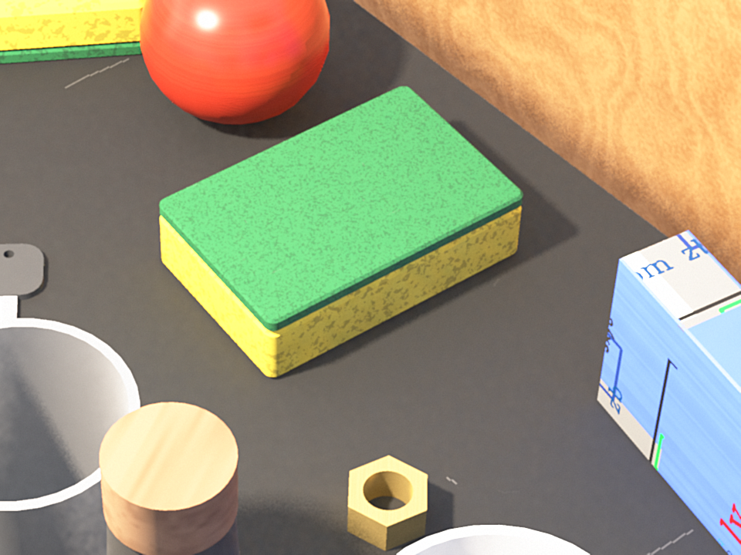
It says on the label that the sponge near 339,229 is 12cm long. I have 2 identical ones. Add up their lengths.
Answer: 24cm
